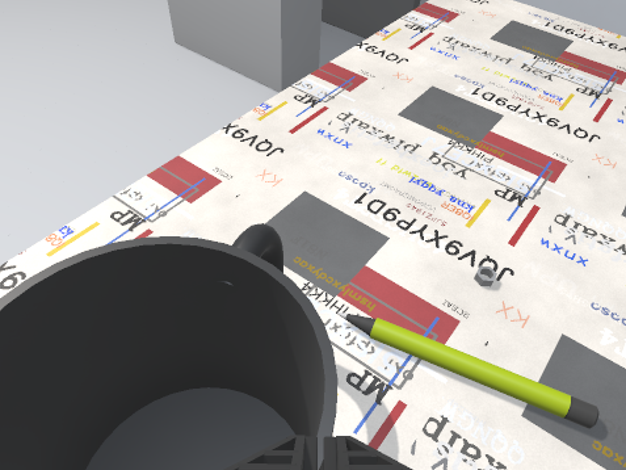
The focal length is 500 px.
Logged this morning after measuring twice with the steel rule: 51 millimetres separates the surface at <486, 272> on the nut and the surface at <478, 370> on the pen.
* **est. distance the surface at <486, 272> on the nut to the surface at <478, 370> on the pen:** 51 millimetres
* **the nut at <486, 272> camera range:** 204 millimetres
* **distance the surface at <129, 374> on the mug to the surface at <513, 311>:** 141 millimetres
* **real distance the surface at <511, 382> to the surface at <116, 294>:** 127 millimetres
